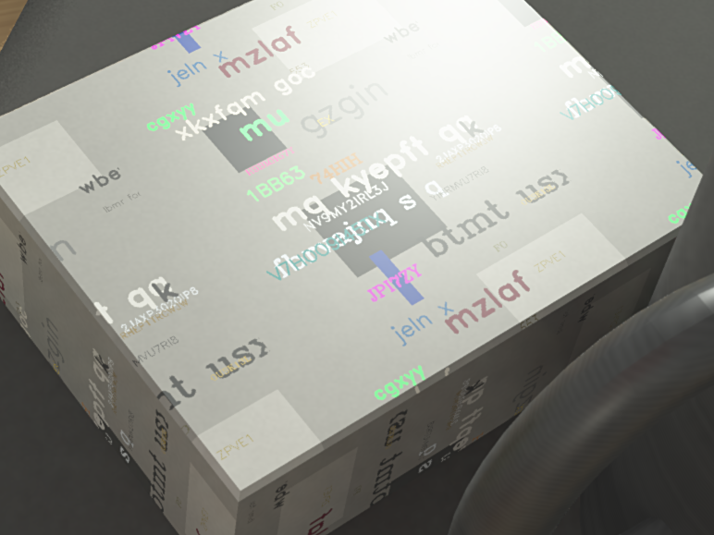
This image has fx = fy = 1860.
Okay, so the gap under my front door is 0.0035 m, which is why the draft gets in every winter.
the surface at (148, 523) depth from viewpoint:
0.26 m.
